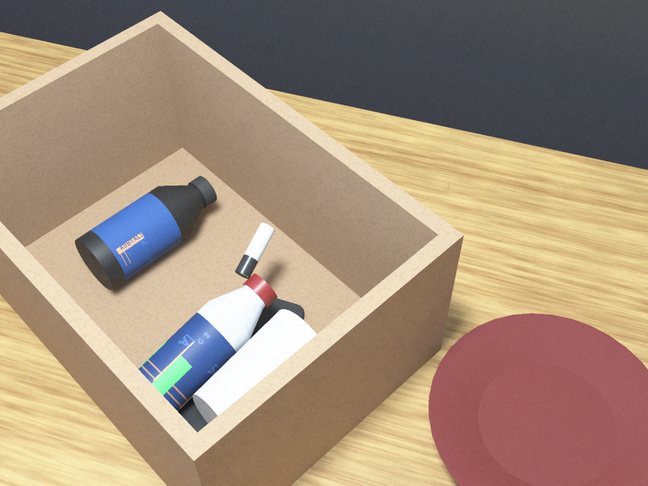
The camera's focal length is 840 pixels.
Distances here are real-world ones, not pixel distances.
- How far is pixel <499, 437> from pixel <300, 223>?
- approx. 10.6 inches
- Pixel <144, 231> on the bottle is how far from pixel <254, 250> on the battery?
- approx. 4.8 inches
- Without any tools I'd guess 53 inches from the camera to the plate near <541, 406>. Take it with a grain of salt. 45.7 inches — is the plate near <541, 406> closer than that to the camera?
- yep
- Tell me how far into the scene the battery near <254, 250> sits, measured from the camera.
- approx. 29.1 inches
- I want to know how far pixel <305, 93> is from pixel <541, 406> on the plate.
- approx. 23.7 inches
